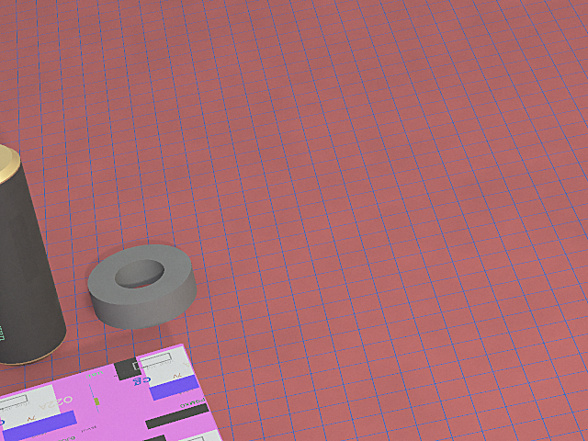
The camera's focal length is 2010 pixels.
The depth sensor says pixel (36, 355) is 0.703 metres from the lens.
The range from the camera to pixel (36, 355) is 0.703 metres.
